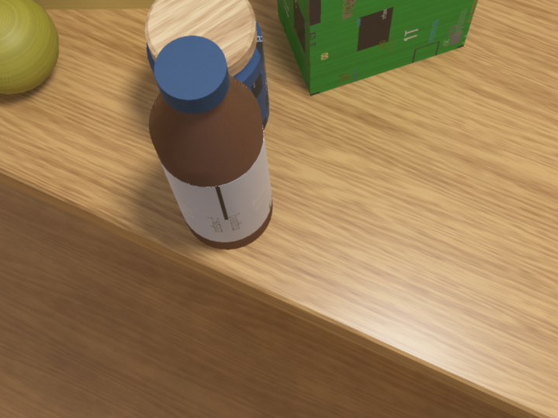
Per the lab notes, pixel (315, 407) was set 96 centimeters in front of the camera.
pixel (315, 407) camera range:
96 centimeters.
